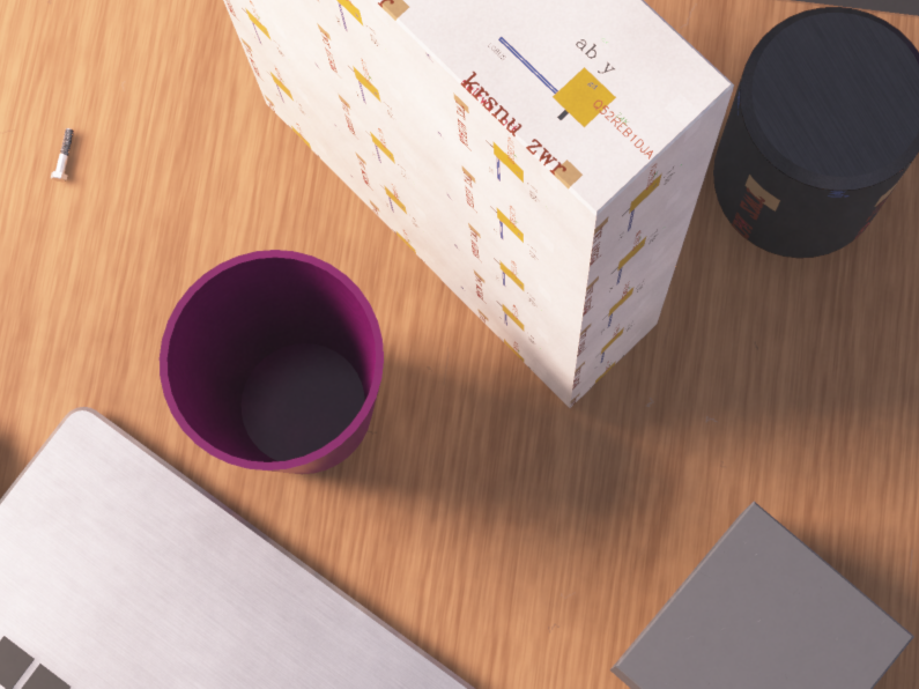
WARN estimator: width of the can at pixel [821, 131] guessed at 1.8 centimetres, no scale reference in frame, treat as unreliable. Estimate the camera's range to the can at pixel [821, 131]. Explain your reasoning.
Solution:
Real size: about 7.1 cm
Edges: (741, 80), (896, 184)
Size in the image = sqrt((896 - 741)^2 + (184 - 80)^2) = 187 px
Focal length: about 1810 px
Depth = focal length * real size / size in the image = 1810 * 7.1 / 187 = 68.7 cm
